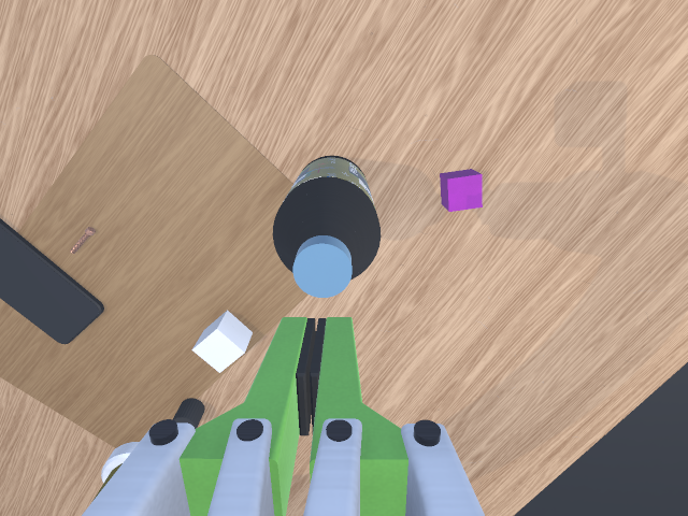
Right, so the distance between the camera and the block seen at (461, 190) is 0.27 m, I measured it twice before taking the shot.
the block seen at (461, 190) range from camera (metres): 0.27
